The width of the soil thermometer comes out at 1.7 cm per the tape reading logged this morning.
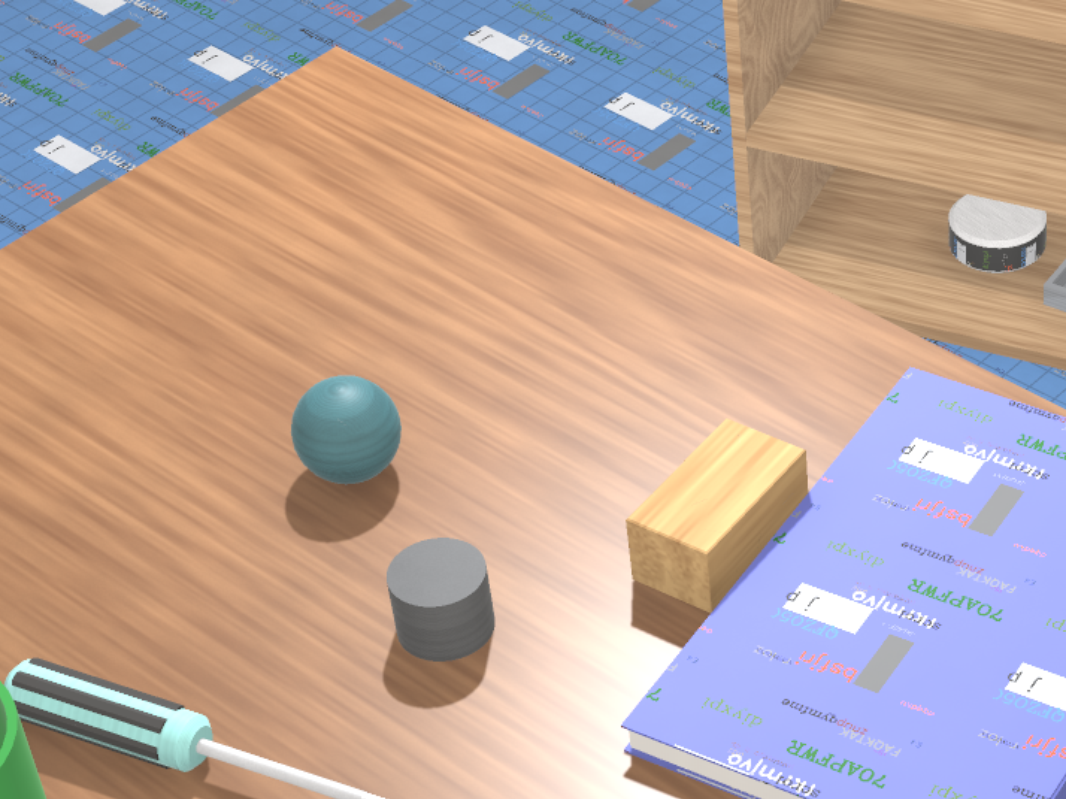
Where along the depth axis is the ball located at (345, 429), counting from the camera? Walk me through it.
Physical size ≈ 3.9 cm
Edge pixels: (307, 391), (384, 468)
Size in pixels = √((384 - 307)² + (468 - 391)²) = 109 px
Focal length ≈ 2870 px
Depth = focal length · physical size / size in pixels = 2870 · 3.9 / 109 = 102.7 cm
